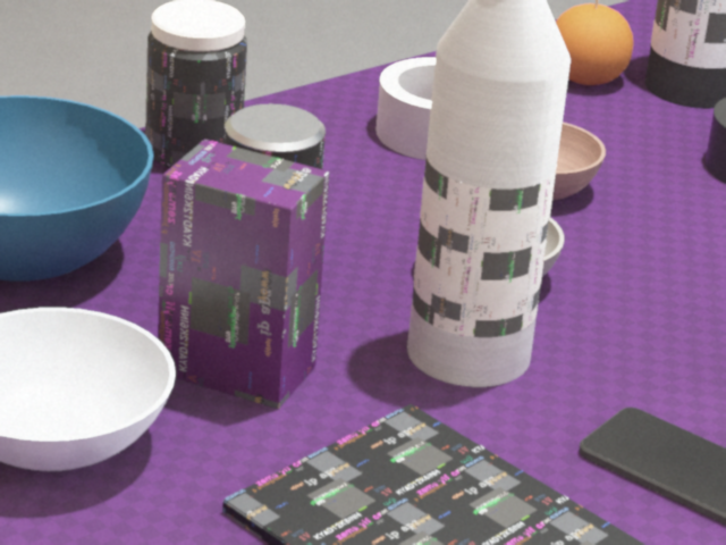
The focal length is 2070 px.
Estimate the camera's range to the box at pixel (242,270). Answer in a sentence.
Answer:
Relative to the camera, the box at pixel (242,270) sits at a depth of 1.35 m.
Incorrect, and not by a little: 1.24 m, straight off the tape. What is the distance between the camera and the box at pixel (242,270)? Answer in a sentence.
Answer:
Along the camera's viewing axis, the box at pixel (242,270) is 1.24 m out.
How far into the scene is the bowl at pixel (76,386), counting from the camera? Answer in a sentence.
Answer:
The depth of the bowl at pixel (76,386) is 1.27 m.
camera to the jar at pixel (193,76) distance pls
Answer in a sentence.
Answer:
The camera sees the jar at pixel (193,76) at a depth of 1.5 m.
